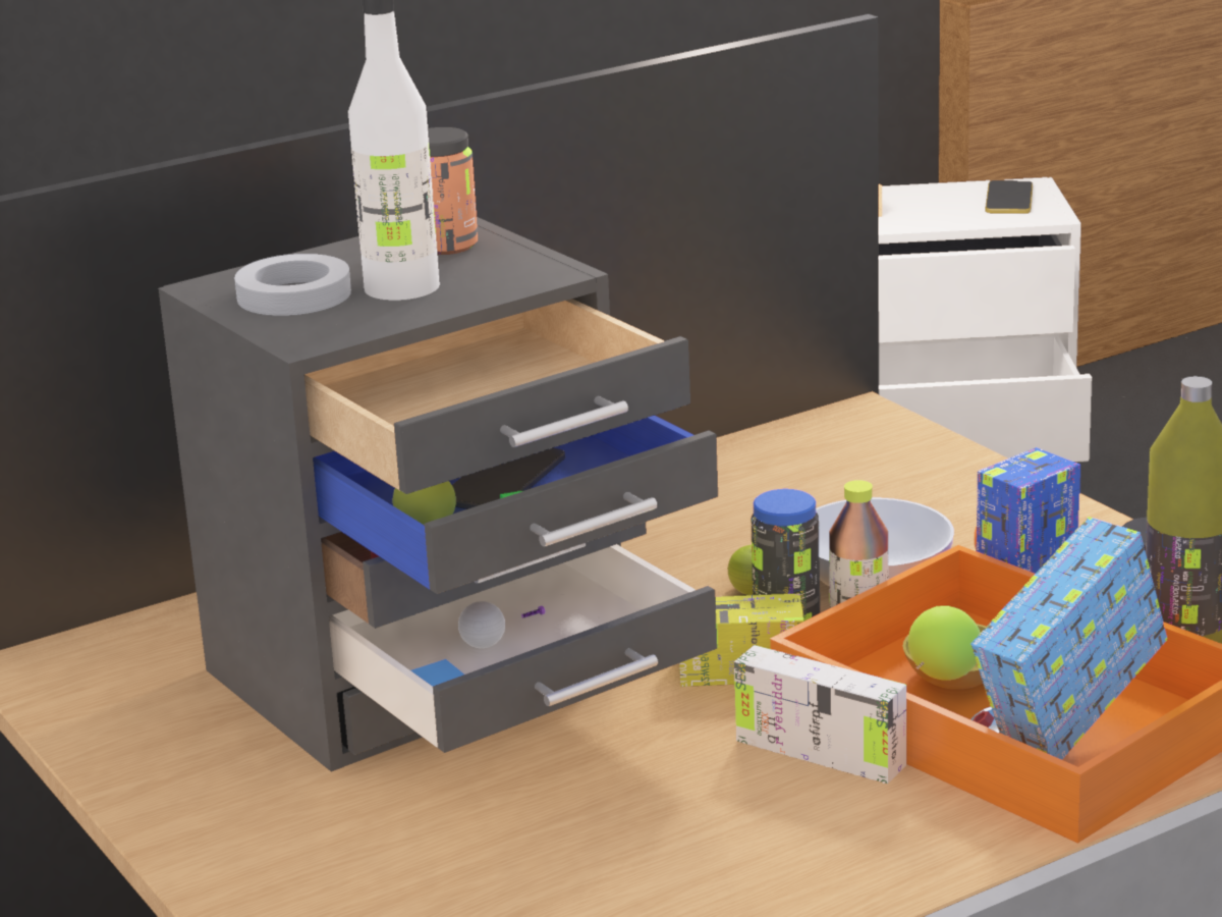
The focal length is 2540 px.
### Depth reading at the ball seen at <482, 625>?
2.56 m

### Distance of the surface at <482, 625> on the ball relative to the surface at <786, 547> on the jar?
0.38 m

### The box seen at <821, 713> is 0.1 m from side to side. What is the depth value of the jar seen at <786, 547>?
2.69 m

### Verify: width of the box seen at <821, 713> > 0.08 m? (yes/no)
Yes

